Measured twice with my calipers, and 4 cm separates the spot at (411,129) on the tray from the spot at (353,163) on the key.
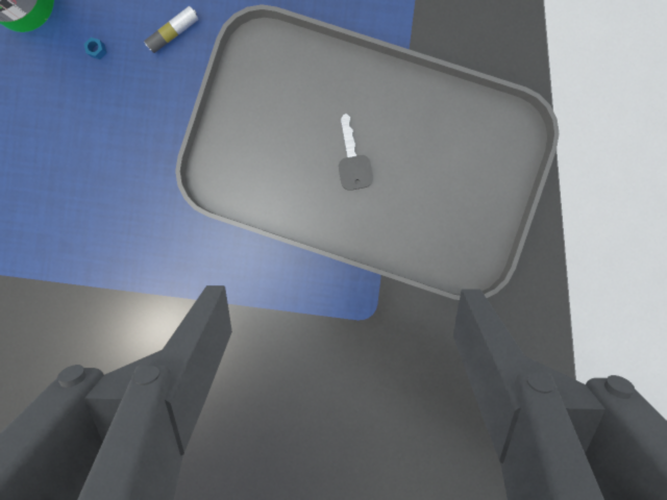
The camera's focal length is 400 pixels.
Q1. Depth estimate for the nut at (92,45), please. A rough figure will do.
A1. Around 24 cm.

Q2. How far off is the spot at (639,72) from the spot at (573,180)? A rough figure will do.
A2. Around 27 cm.

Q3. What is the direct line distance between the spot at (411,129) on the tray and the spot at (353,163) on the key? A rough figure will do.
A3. 4 cm.

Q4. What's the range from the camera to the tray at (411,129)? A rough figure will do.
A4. Around 24 cm.

